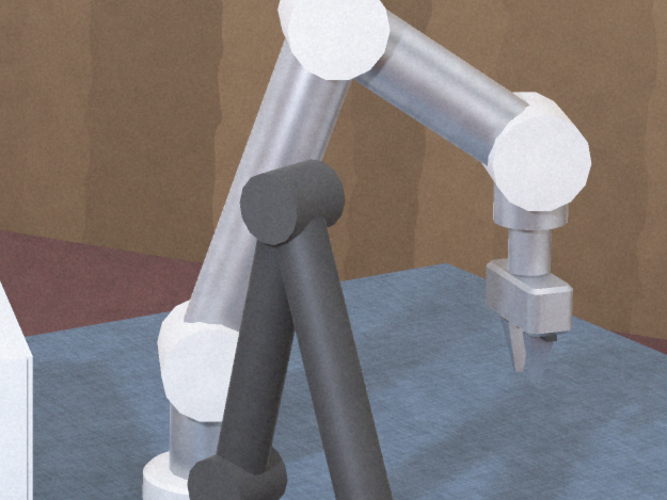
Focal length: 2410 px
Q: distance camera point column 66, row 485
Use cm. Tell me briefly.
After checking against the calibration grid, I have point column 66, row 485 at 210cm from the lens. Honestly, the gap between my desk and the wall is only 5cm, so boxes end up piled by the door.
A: Depth: 210 cm.
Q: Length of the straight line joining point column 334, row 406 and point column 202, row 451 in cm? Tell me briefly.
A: I get 34 cm.
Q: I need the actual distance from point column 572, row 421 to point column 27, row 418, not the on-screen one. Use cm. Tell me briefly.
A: I get 68 cm.
